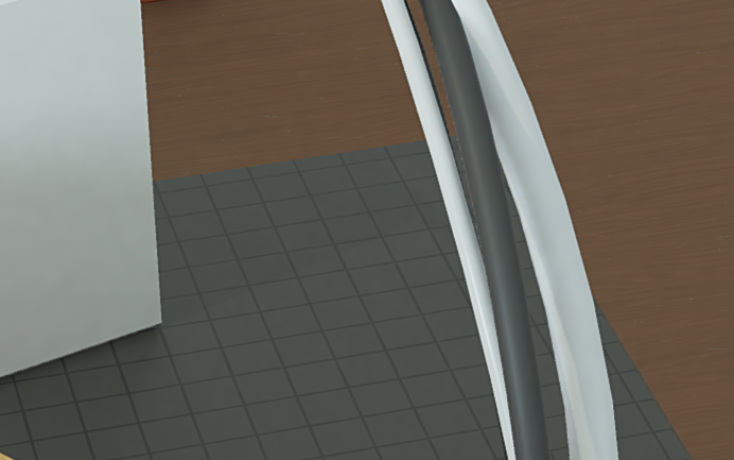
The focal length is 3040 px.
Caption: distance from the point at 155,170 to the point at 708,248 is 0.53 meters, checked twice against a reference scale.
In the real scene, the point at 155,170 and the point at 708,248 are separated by 0.53 meters, point to point.
